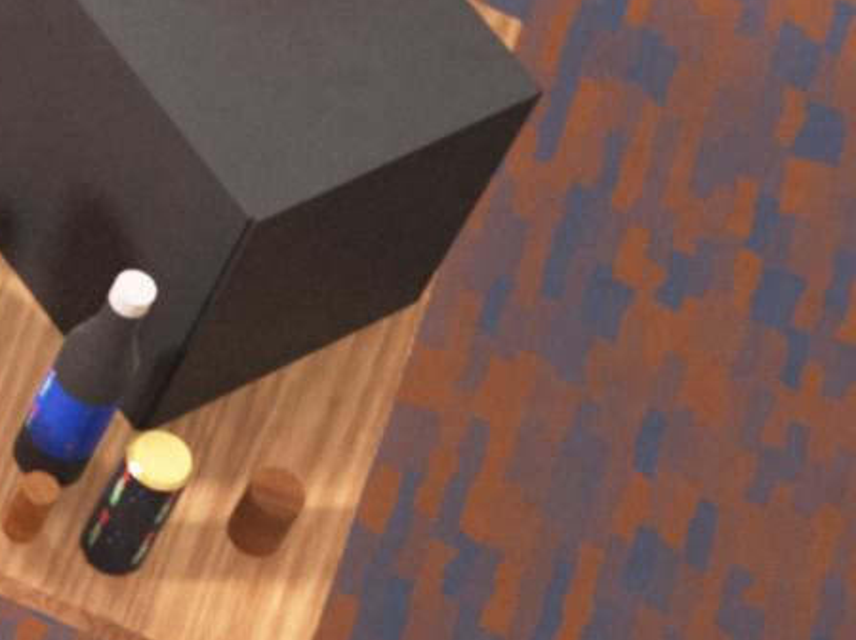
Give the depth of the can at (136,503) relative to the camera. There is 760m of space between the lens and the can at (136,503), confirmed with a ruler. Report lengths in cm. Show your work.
760m can't be right, so I'll go by the picture.
Real size: about 5.2 cm
Endpoints: (107, 487), (167, 520)
Size in the image = sqrt((167 - 107)^2 + (520 - 487)^2) = 68 px
Focal length: about 4620 px
Distance from the camera = focal length * real size / size in the image = 4620 * 5.2 / 68 = 353.3 cm
